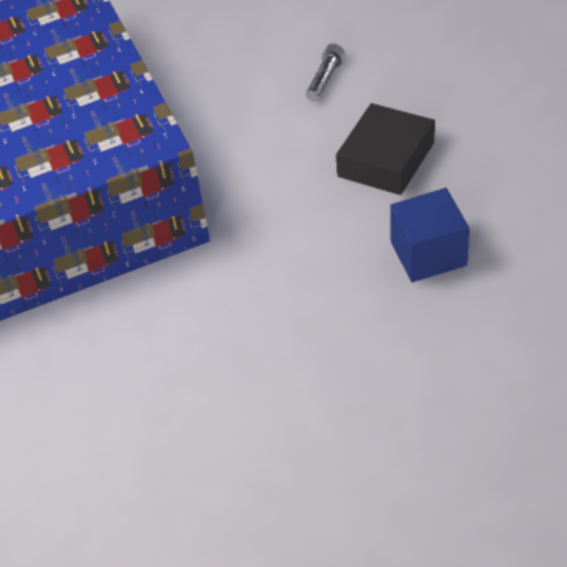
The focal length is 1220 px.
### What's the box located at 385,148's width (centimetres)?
6 cm or so.

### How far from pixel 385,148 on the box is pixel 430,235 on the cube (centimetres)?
11 cm or so.

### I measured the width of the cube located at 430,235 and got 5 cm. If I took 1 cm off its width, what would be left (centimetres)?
That comes to 4 cm.

